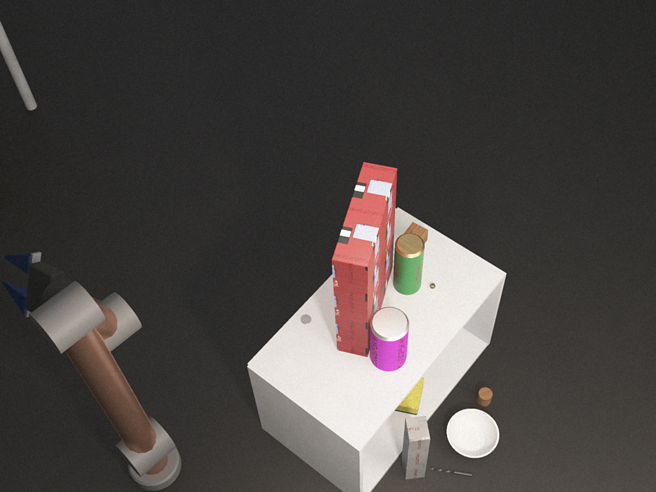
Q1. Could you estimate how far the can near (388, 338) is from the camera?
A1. approx. 4.9 ft

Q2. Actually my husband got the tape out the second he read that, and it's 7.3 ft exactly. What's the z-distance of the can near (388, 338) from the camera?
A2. 7.3 ft

